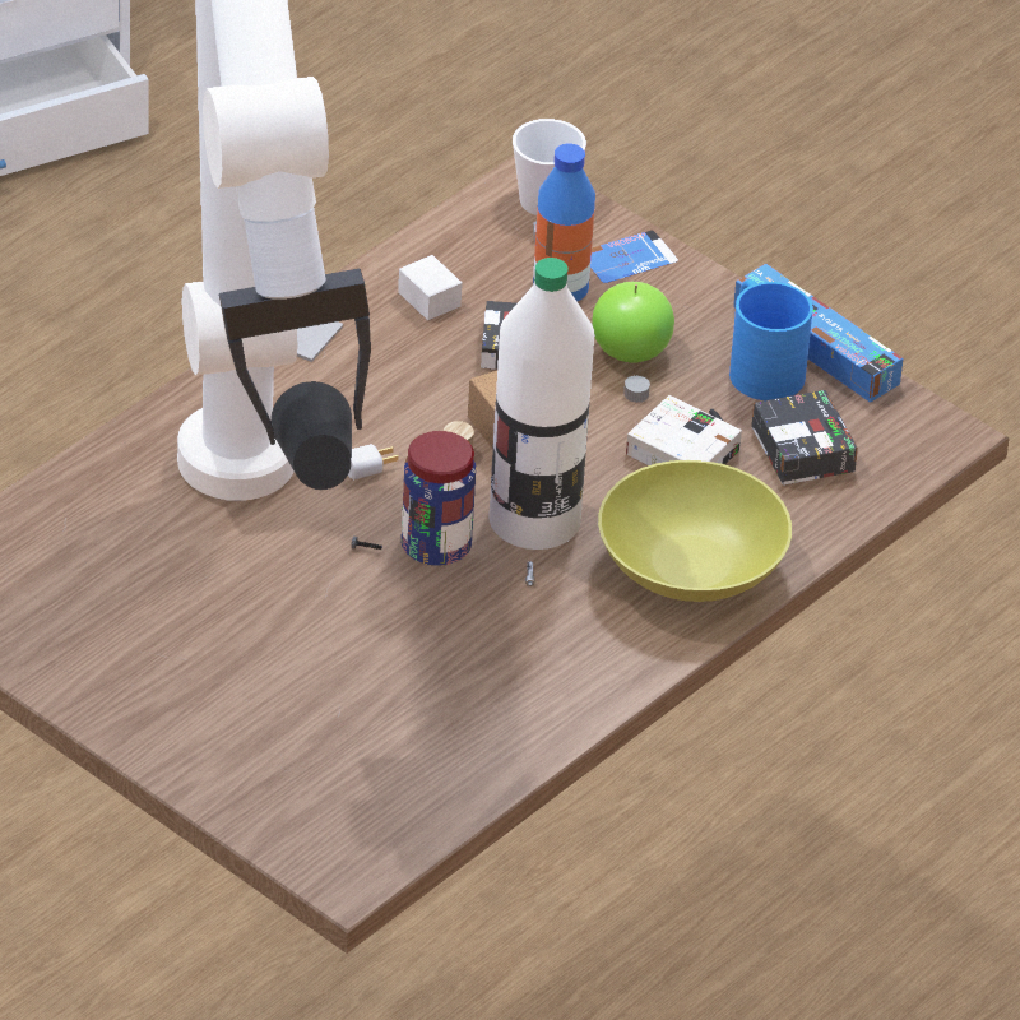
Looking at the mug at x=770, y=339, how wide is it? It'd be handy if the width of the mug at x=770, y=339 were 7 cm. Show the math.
Depth ≈ 571.3 cm
Endpoints: (734, 337), (809, 344)
Span in the image = √((809 − 734)² + (344 − 337)²) = 75 px
Focal length ≈ 5870 px
Physical span = depth × span in the image ÷ focal length = 571.3 × 75 ÷ 5870 = 7.3 cm
